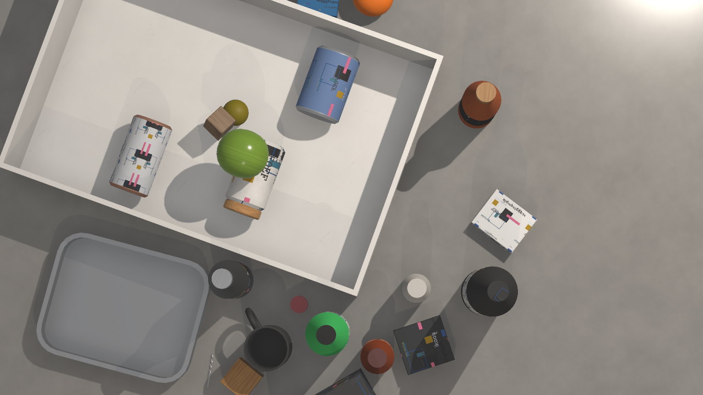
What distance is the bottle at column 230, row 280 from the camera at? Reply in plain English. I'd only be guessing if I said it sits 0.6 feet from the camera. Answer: Depth: 7.8 feet.
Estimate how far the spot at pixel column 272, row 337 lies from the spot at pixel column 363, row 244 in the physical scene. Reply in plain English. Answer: Straight line: 0.7 feet.
